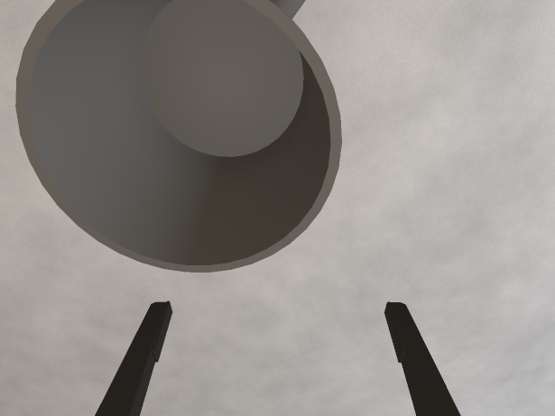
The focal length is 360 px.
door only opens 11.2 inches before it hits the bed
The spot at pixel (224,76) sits 6.9 inches from the camera.
